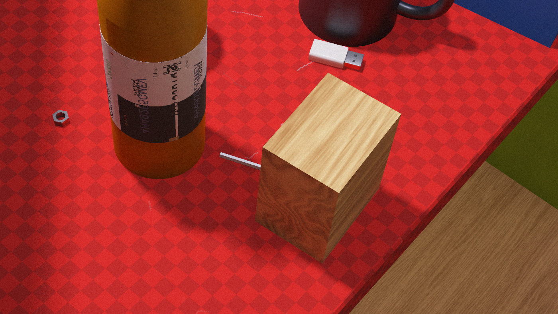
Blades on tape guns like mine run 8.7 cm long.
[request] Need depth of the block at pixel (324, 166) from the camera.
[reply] Somewhere near 52.4 cm.
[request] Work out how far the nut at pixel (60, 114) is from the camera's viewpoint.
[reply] The nut at pixel (60, 114) sits about 62.7 cm away.
